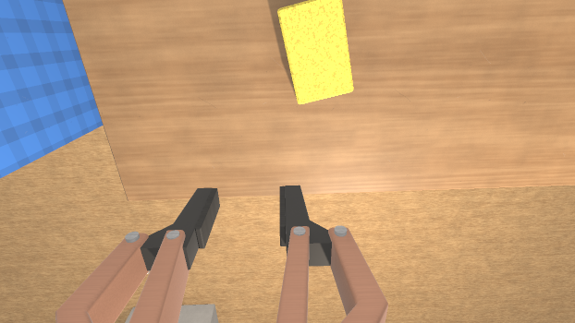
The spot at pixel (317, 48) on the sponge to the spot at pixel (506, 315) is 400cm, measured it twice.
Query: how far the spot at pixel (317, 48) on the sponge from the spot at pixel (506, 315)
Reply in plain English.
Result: That's given as 400cm.
